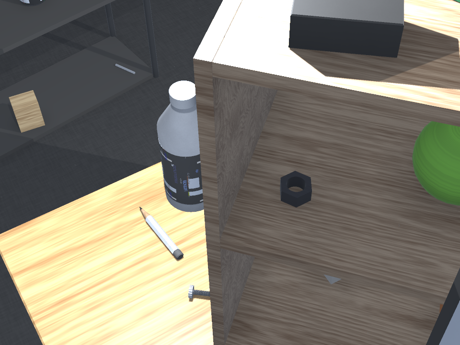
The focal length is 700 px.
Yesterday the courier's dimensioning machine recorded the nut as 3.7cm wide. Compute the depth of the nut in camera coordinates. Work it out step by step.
Real size: about 3.7 cm (your figure)
Endpoints: (280, 189), (311, 189)
Size in pixels = 311 - 280 = 31 px
Distance = focal length * real size / size in pixels = 700 * 3.7 / 31 = 83.5 cm
